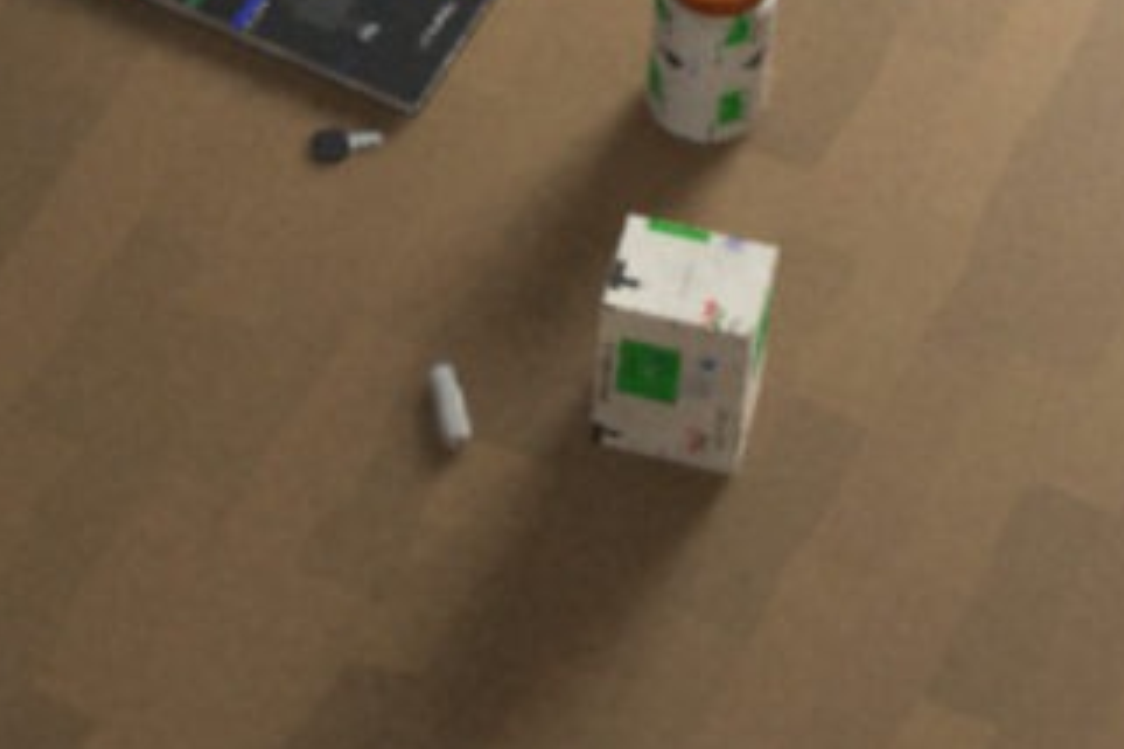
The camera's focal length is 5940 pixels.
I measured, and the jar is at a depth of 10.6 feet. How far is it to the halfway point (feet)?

5.3 feet

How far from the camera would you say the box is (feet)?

approximately 10.2 feet

